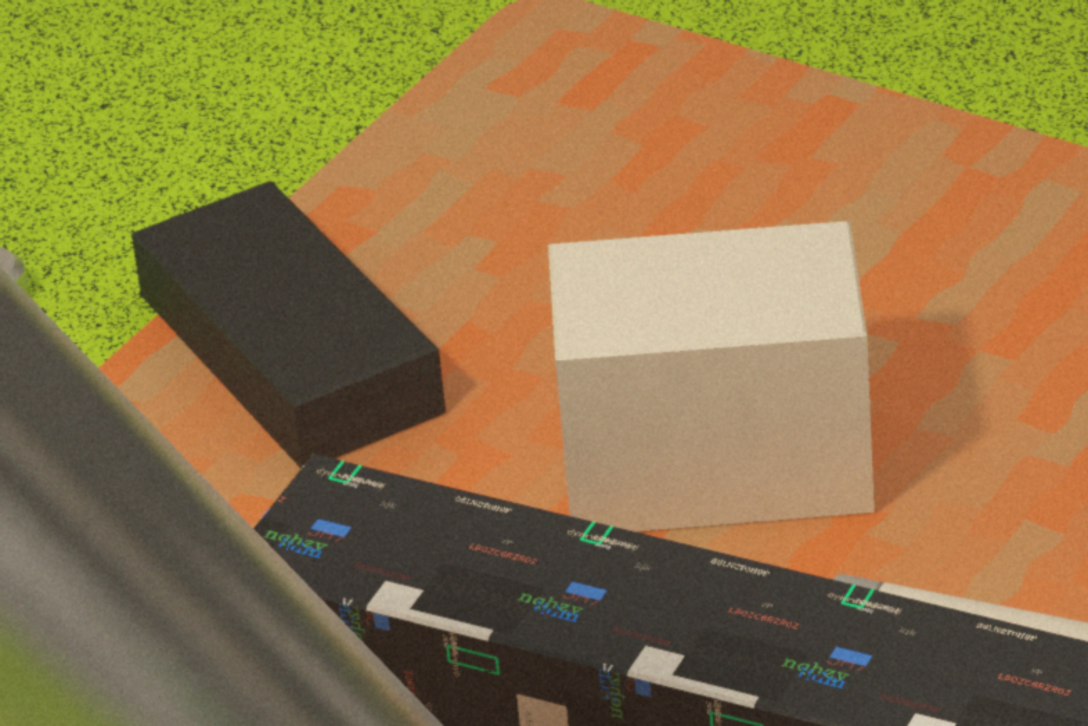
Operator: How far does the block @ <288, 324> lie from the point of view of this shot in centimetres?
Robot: About 115.1 cm
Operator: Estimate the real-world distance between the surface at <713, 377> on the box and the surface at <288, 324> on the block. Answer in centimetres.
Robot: About 12 cm
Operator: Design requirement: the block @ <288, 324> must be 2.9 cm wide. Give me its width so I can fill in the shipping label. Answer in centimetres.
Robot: About 4.3 cm
